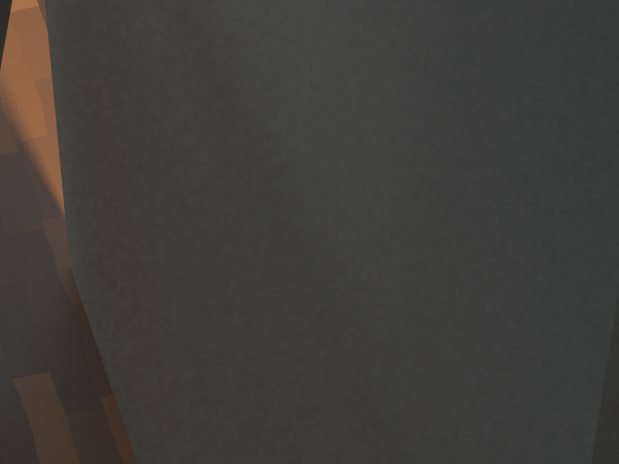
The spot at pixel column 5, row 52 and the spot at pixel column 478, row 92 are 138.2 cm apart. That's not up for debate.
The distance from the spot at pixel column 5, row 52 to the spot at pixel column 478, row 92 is 138.2 cm.
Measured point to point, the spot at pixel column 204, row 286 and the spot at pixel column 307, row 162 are 31.3 cm apart.
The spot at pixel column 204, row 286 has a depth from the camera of 122.8 cm.
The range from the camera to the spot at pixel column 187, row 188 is 121.5 cm.
